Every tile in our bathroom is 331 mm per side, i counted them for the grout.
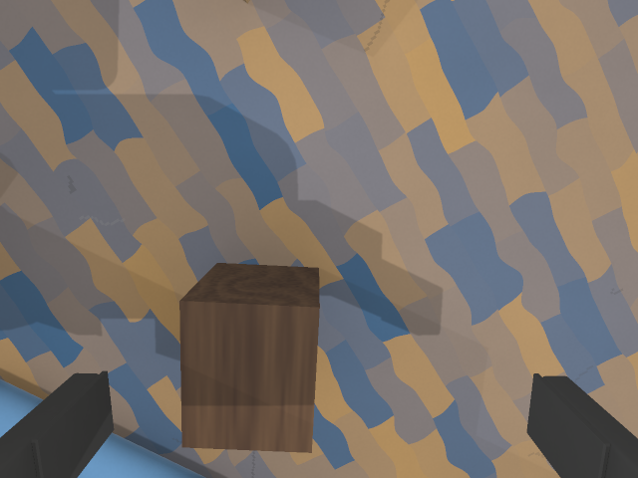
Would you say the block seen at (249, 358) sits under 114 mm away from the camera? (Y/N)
Y.
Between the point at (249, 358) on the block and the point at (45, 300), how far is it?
About 76 mm.
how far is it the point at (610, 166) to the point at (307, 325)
Roughly 100 mm.
